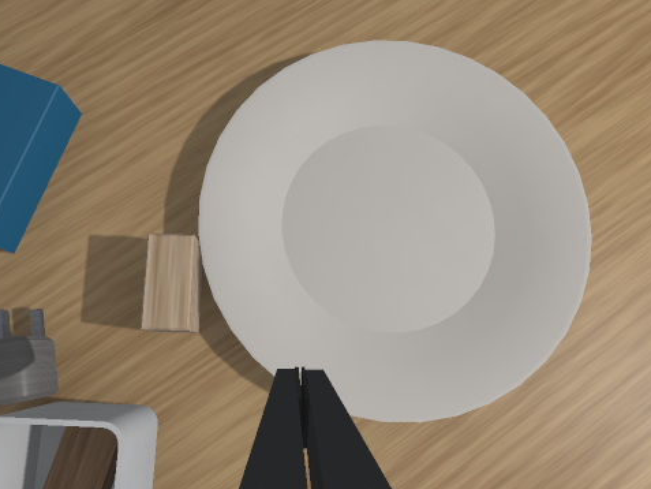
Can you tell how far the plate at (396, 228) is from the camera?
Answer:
30.4 cm.
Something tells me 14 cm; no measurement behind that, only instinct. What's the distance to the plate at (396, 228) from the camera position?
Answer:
30.4 cm.
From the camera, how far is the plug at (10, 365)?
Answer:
22.1 cm.
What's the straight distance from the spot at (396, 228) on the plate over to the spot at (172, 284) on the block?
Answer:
14.6 cm.
